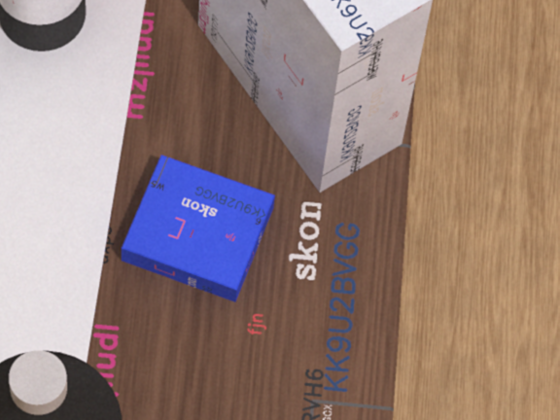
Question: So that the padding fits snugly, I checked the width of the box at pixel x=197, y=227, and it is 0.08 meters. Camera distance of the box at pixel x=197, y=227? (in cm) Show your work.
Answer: Real size = 8.0 cm, as given
Edge pixels: (139, 206), (255, 249)
Apparent size = √((255 - 139)² + (249 - 206)²) = 124 px
Focal length ≈ 2730 px
Depth = focal length · real size / apparent size = 2730 · 8.0 / 124 = 176.1 cm
